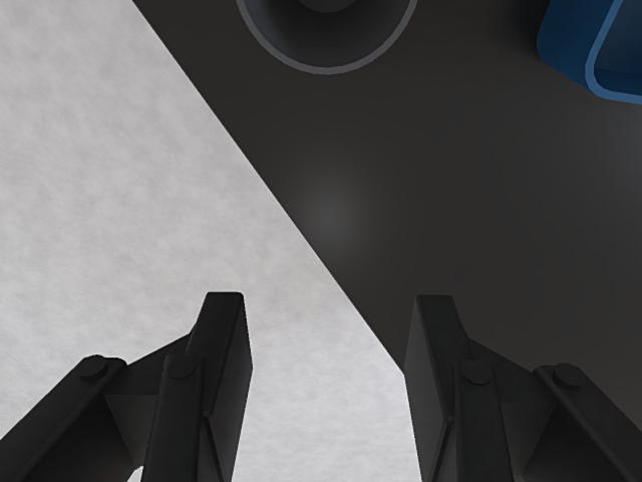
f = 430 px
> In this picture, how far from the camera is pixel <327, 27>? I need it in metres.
0.23 meters.
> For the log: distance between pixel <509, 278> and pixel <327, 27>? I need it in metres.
0.253 meters.
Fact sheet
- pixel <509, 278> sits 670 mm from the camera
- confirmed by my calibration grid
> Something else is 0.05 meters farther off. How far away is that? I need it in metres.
0.72 meters.
